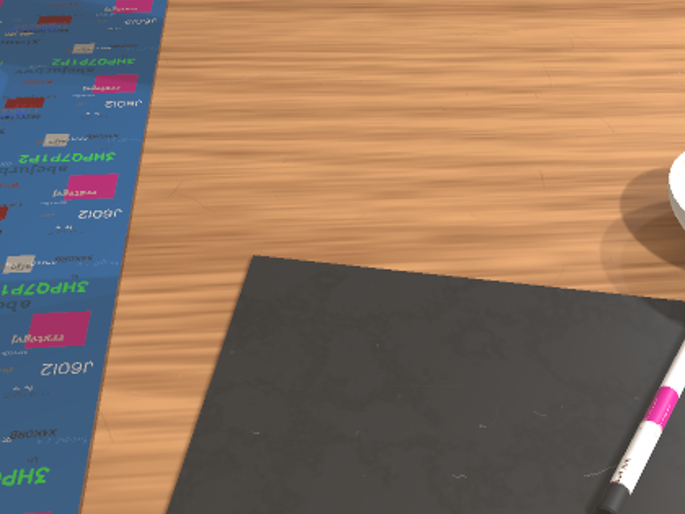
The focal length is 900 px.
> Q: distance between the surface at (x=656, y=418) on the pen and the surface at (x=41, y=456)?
About 91.7 centimetres
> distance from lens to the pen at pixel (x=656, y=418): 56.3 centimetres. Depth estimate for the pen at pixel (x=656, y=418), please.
56.3 centimetres
